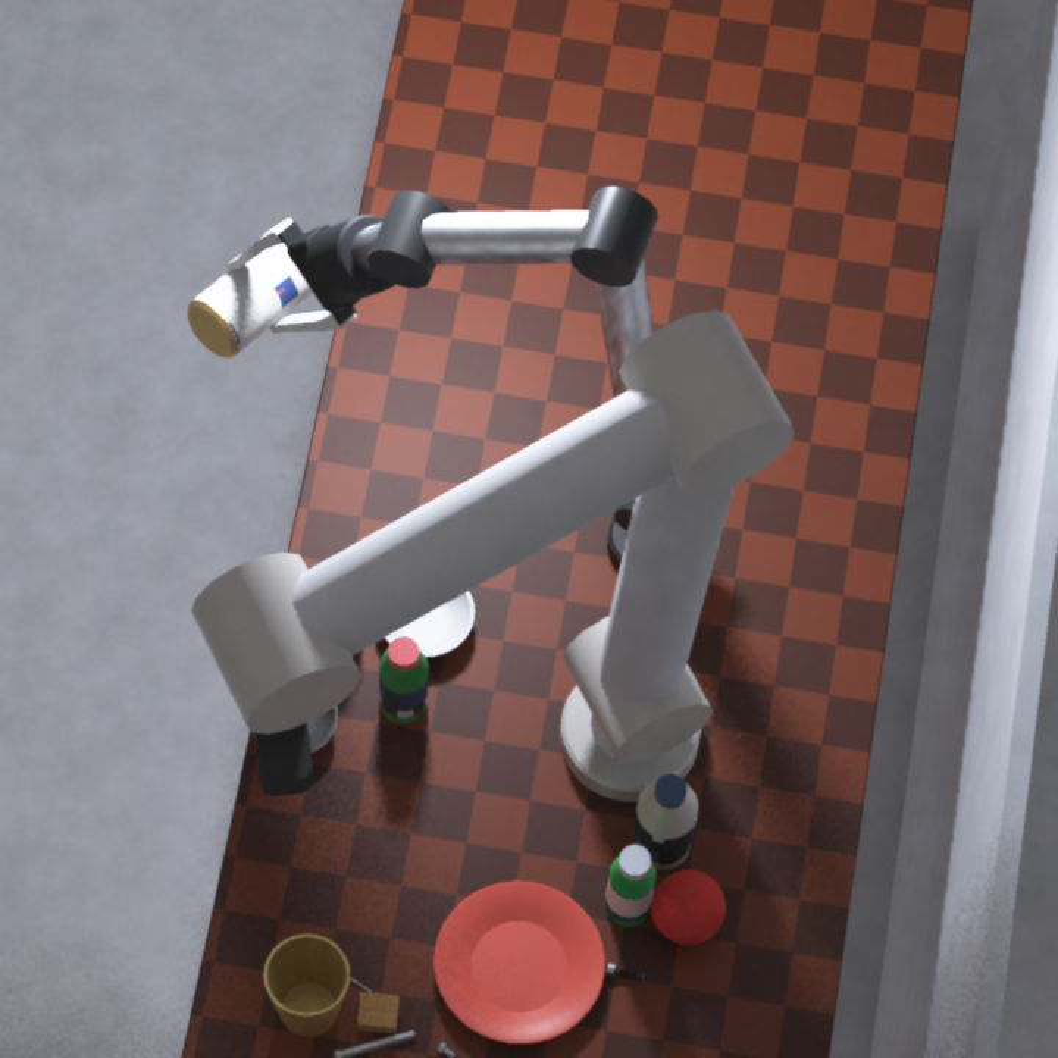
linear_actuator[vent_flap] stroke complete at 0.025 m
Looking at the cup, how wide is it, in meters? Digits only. 0.08
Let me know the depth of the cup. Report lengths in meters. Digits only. 3.68
